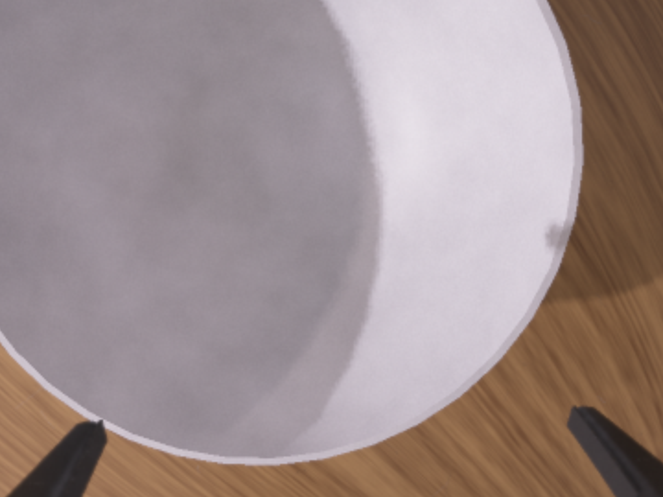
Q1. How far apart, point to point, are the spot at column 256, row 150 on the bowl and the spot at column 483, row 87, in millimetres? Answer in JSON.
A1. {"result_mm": 88}

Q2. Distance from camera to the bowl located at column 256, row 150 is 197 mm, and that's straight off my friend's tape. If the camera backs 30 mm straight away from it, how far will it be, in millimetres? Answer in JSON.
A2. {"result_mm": 227}

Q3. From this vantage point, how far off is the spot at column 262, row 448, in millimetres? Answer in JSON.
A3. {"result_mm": 159}

